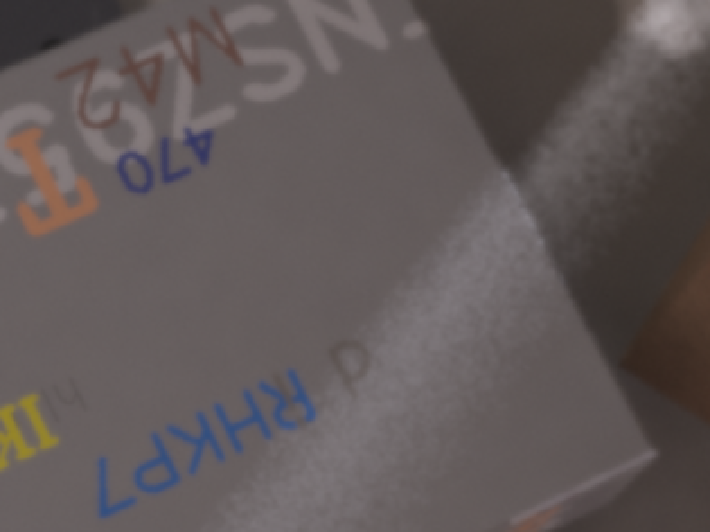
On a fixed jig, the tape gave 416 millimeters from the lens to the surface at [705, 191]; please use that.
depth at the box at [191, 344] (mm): 371
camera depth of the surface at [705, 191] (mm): 416
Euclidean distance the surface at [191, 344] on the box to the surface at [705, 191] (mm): 80
